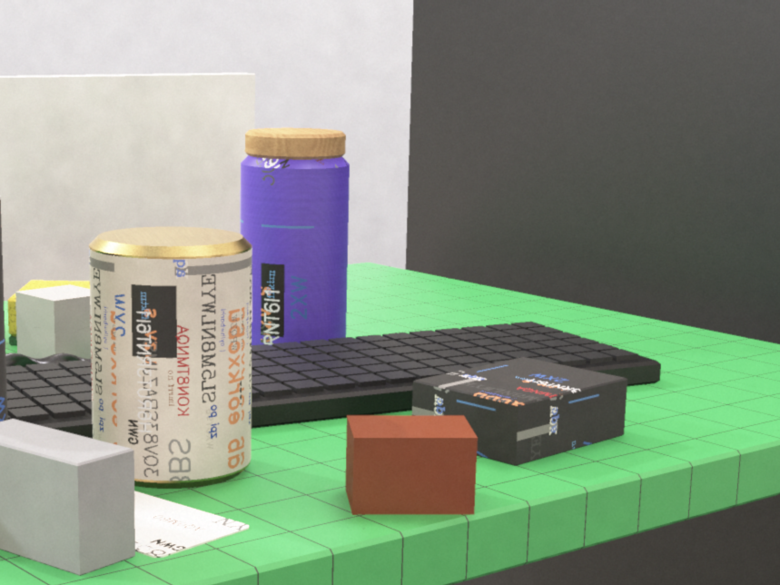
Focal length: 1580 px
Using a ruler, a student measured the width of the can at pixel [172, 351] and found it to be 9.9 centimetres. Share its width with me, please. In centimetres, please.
9.9 centimetres
